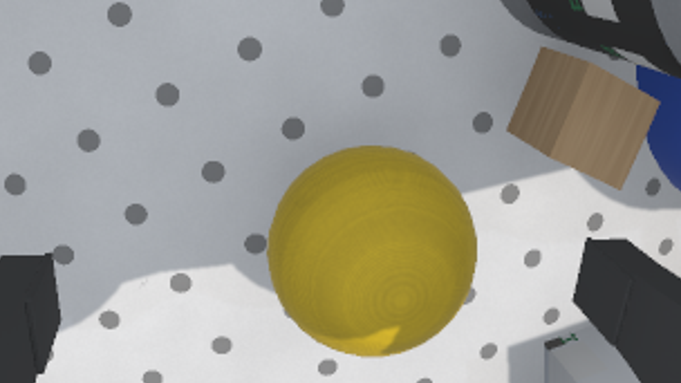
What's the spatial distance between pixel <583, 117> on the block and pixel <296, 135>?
6.2 cm

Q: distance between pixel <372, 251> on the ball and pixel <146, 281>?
6.3 cm

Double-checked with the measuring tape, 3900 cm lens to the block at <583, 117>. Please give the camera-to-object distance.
3900 cm can't be right. It looks like about 14.1 cm.

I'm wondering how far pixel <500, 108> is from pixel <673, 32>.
6.8 cm

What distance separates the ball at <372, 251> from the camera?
12 cm

